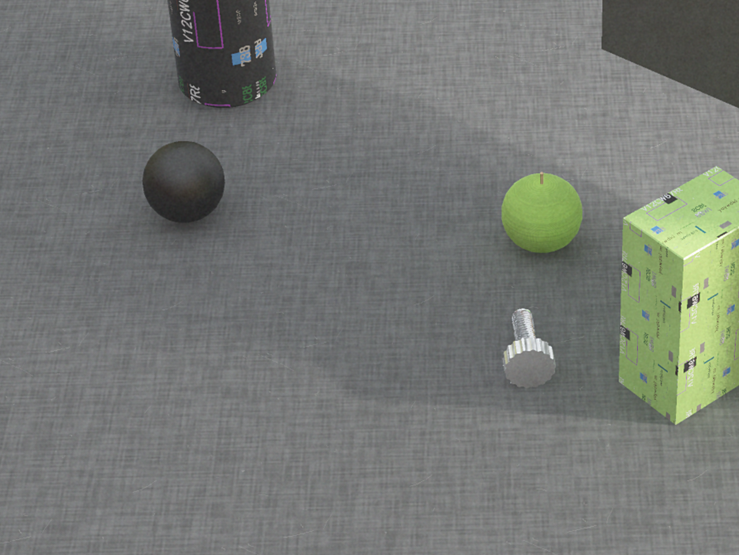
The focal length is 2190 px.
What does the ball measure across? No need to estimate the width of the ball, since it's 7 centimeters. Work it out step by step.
Physical size = 7.0 cm (your figure)
Answer: 7.0 cm
